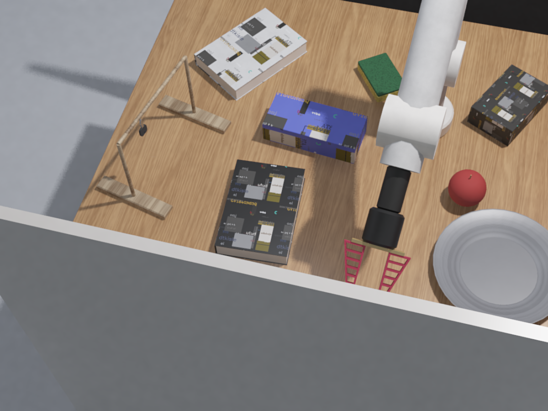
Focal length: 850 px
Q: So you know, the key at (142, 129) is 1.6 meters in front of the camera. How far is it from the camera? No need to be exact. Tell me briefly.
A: In camera coordinates, the key at (142, 129) has a depth of 1.6 meters.
